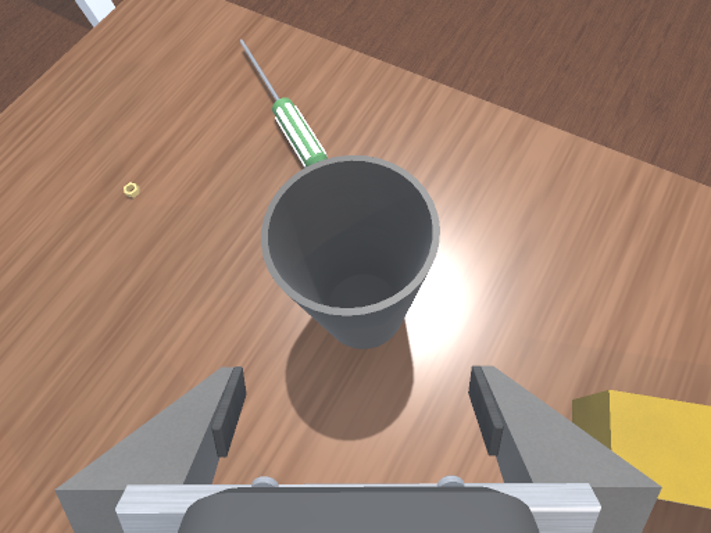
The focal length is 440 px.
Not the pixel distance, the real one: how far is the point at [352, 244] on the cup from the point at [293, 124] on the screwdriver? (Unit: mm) About 125 mm, straight-line.
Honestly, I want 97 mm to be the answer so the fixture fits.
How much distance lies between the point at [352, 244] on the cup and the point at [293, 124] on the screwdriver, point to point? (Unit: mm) Approximately 125 mm.
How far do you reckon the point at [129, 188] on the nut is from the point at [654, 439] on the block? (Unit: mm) Around 368 mm, point to point.
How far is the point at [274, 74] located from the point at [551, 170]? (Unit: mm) Roughly 239 mm in a straight line.
